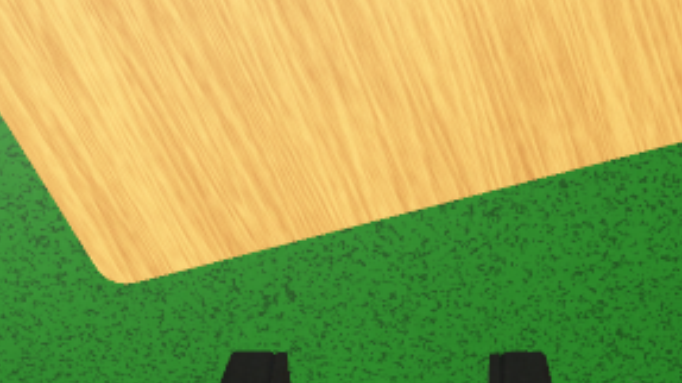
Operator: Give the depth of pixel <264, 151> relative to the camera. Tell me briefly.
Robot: Around 46.7 centimeters.
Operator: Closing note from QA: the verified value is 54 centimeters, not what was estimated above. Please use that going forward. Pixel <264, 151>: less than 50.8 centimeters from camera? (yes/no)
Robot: no
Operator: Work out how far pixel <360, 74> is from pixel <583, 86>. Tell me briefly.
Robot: 9.8 centimeters
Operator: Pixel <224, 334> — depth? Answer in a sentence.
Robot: That's 61.2 centimeters.
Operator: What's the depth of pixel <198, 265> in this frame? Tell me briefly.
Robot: Depth: 58.3 centimeters.
